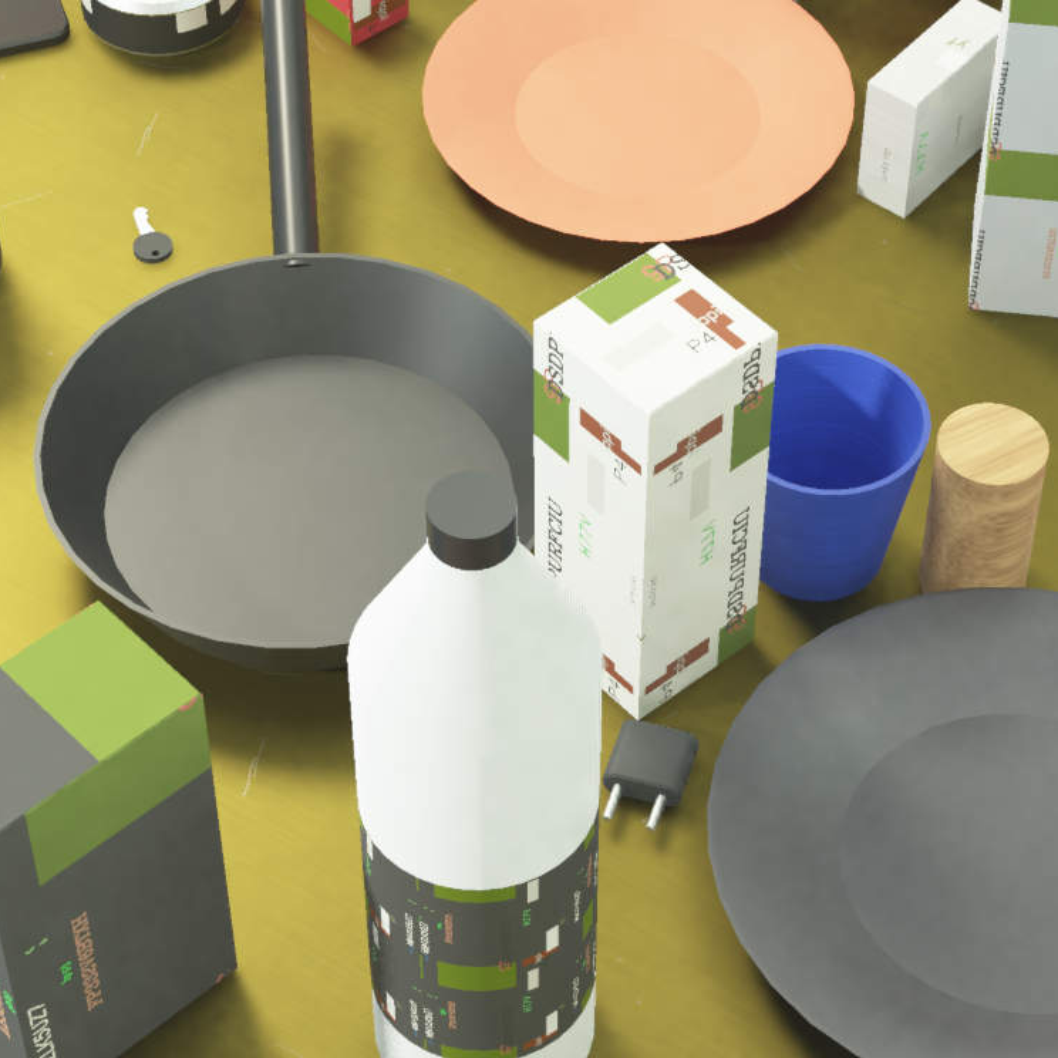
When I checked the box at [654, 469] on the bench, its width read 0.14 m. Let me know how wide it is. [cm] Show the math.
True size ≈ 14.0 cm, as given
No estimate is needed, so the answer is 14.0 cm.
